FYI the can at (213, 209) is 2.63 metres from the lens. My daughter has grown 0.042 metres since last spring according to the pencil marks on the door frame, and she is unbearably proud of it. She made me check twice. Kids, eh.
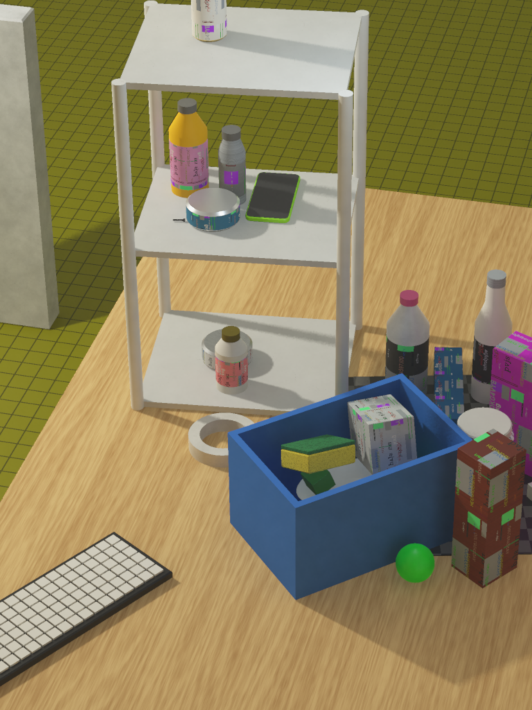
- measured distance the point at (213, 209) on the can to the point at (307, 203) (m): 0.14
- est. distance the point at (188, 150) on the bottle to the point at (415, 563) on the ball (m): 0.65
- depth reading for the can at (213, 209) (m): 2.63
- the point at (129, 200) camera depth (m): 2.56
